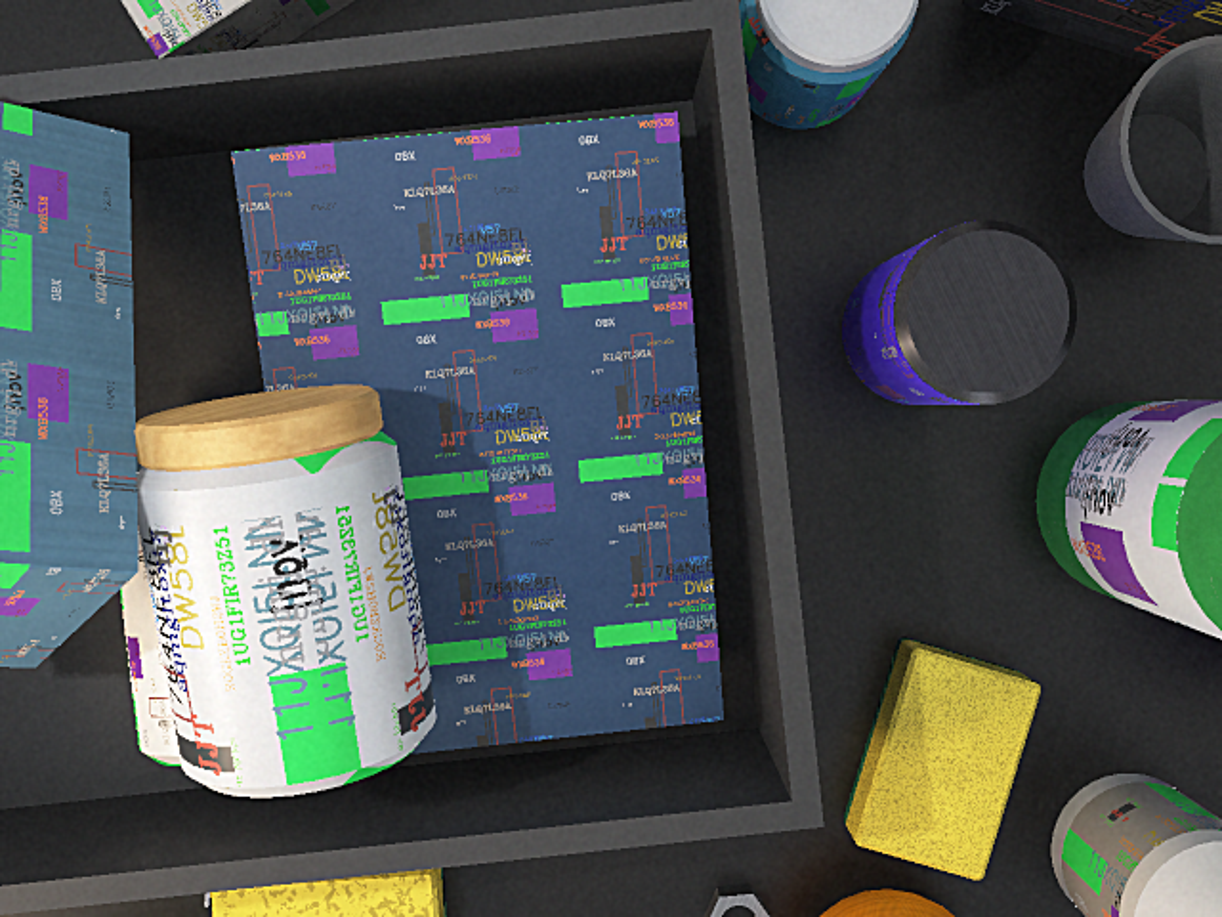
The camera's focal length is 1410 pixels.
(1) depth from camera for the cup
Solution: approximately 0.617 m
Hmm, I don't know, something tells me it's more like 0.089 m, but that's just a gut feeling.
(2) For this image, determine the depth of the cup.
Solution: approximately 0.617 m
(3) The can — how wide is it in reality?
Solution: approximately 0.064 m
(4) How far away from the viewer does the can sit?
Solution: approximately 0.502 m
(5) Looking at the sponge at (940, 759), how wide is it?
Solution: approximately 0.062 m
